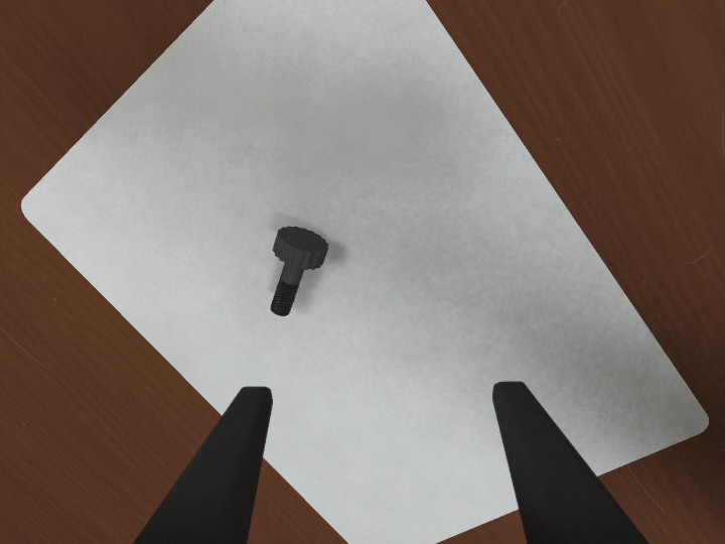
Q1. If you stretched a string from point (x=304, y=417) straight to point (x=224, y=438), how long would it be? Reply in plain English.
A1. Close to 7.9 in.

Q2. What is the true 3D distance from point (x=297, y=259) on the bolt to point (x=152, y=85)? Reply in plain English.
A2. roughly 3.9 in

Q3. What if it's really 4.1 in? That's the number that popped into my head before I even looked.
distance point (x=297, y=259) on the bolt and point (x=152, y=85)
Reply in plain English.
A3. Just about 3.9 in.

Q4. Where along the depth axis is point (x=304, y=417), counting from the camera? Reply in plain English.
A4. Roughly 12.1 in.

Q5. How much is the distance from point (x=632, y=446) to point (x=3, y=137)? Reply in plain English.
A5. Straight line: 13.7 in.

